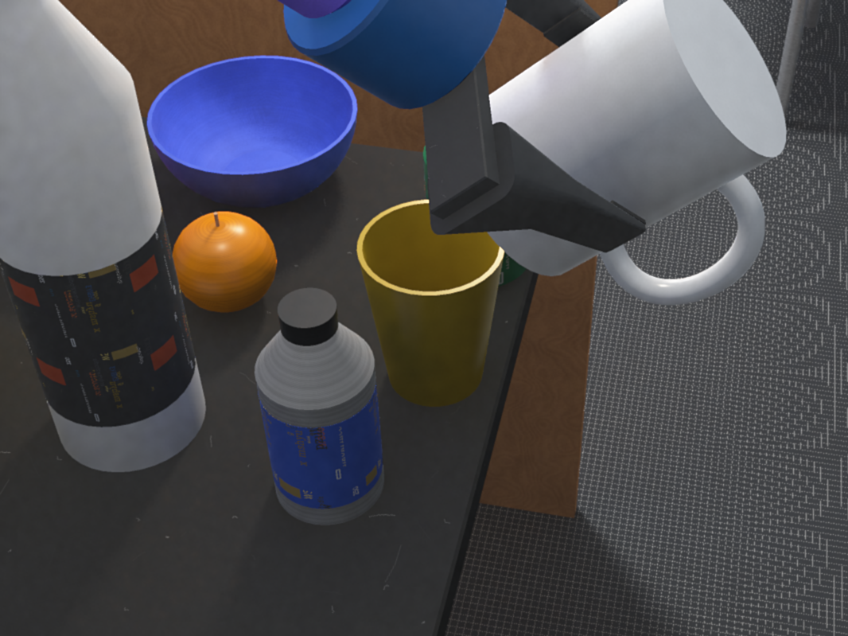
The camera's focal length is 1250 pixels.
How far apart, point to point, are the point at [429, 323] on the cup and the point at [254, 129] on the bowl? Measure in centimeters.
Approx. 33.2 centimetres
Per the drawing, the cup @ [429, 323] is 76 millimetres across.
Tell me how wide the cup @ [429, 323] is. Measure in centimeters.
7.6 centimetres
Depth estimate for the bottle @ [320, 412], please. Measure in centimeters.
Approx. 65.2 centimetres
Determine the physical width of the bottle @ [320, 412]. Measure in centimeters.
Approx. 6.1 centimetres
